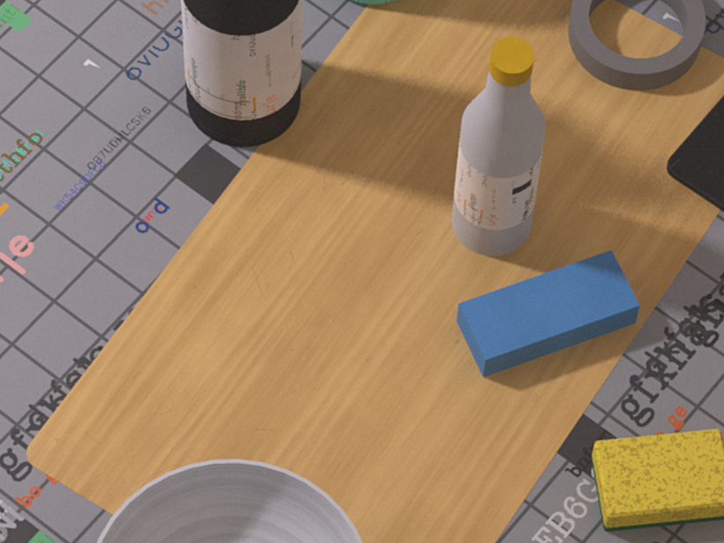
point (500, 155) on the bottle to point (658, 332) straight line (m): 0.2
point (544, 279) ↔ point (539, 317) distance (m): 0.03
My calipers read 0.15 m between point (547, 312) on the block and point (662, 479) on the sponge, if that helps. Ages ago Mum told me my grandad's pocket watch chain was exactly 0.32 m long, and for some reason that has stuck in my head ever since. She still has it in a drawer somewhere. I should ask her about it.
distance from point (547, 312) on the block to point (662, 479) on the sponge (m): 0.15
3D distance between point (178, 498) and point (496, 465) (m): 0.23
